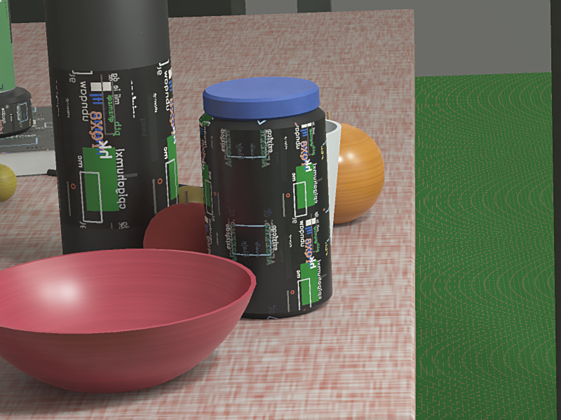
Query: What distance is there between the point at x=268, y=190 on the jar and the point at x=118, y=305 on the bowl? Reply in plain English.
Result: About 0.12 meters, straight-line.
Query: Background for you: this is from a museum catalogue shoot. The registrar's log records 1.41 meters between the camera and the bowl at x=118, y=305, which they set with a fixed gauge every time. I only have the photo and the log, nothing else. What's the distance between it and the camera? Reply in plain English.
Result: No need to estimate: it's 1.41 meters.
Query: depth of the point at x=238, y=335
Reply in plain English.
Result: It's 1.41 meters away.
